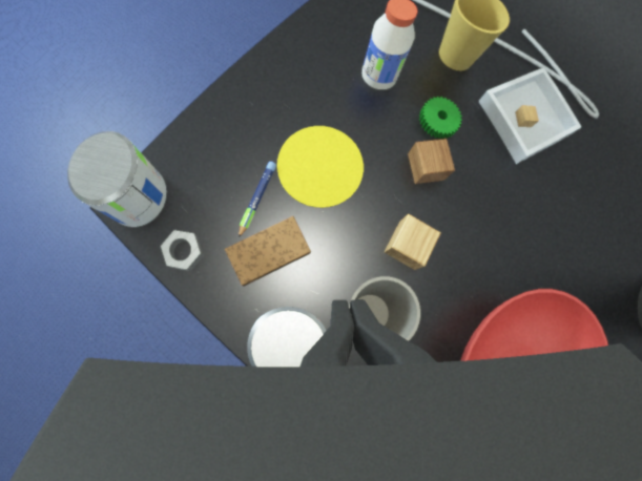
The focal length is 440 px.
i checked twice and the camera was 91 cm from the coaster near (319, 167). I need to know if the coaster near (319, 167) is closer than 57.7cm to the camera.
No.

